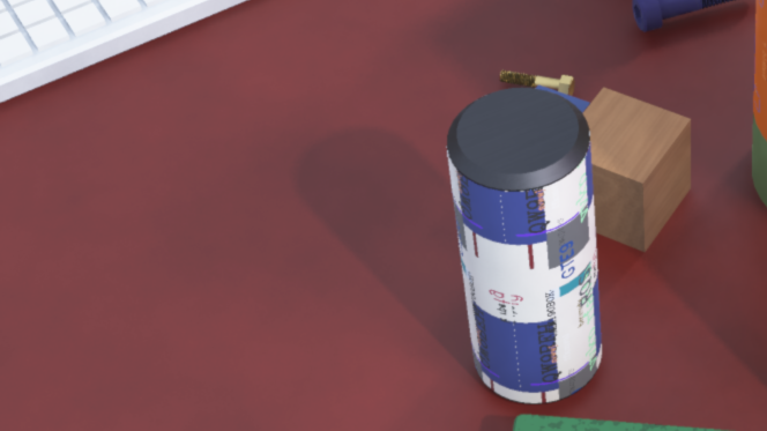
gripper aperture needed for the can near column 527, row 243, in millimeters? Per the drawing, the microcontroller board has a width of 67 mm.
Around 52 mm, I'd say.
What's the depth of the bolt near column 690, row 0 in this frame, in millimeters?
Looks like 923 mm.
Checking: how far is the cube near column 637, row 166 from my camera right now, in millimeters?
That's 800 mm.
